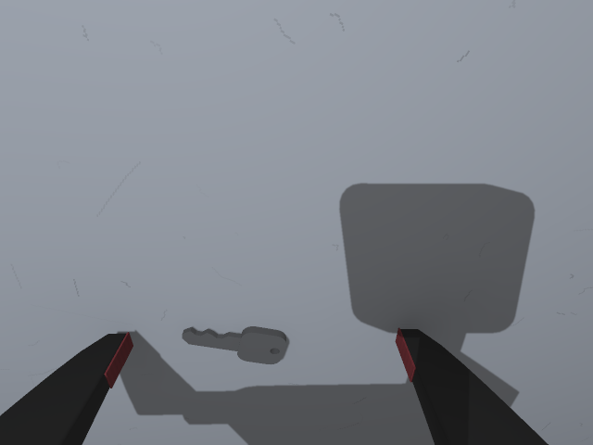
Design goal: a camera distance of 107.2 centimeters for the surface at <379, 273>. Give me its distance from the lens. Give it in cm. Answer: 11.6 centimeters.
